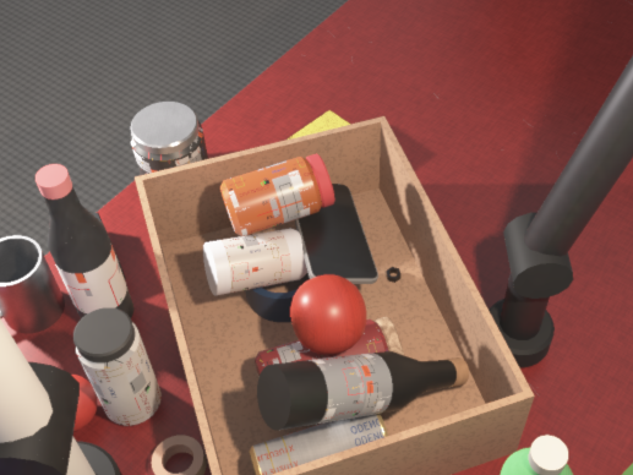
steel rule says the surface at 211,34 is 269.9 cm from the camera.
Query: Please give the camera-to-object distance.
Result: 269.9 cm
